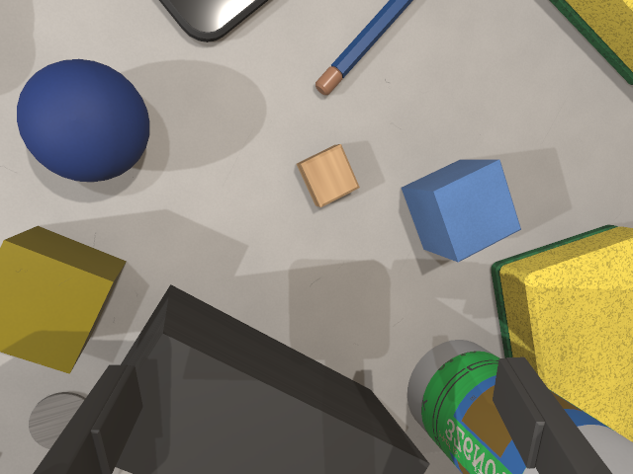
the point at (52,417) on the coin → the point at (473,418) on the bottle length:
165 mm.
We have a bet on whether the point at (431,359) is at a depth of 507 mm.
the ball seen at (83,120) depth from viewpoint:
140 mm.
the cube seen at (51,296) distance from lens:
150 mm.
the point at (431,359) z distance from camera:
222 mm.
